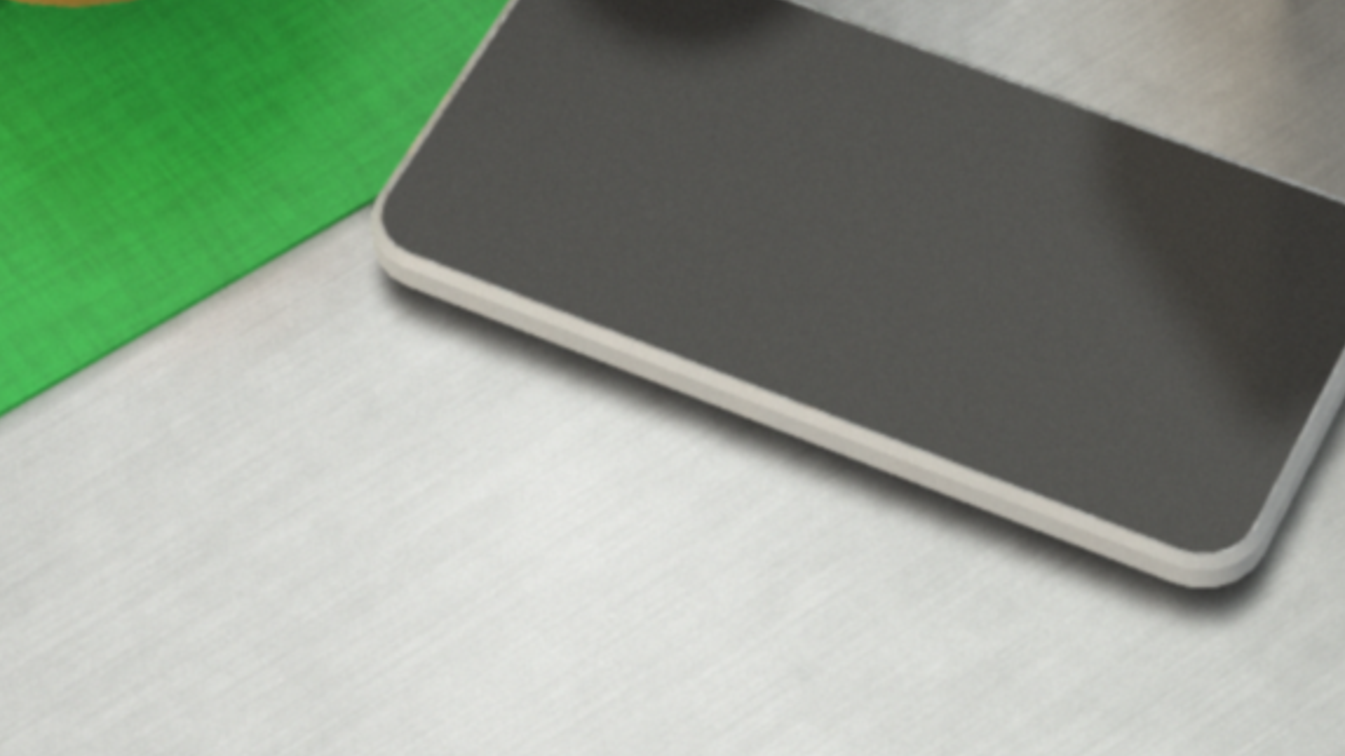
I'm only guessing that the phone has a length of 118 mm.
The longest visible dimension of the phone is 153 mm.
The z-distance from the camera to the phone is 774 mm.
